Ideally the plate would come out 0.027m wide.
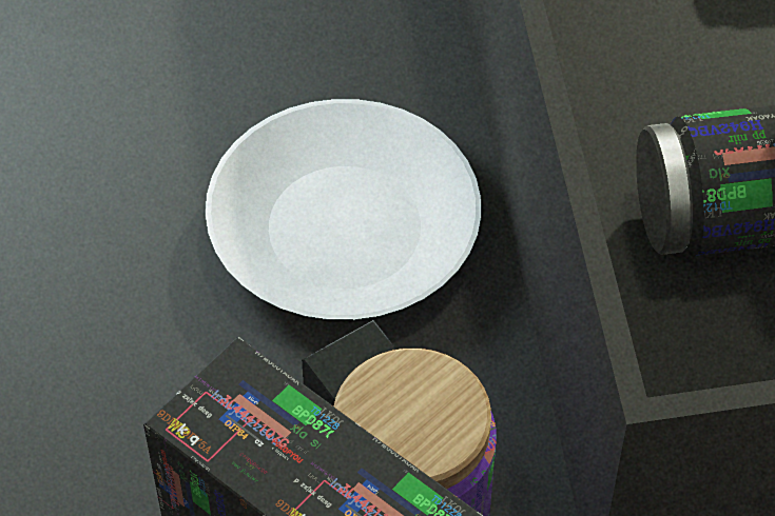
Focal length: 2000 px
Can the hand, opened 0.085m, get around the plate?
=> no
